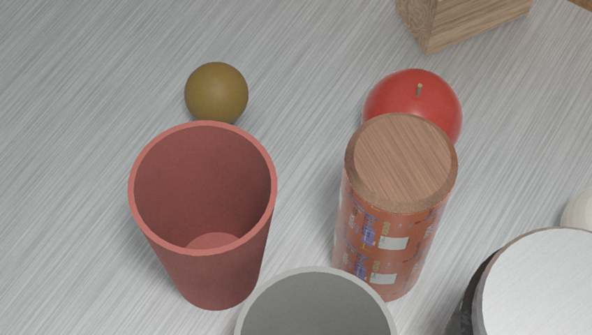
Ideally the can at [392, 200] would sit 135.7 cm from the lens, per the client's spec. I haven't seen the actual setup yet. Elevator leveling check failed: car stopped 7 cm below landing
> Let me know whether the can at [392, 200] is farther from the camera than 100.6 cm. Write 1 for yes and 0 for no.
0
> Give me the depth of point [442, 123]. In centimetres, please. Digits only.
54.5
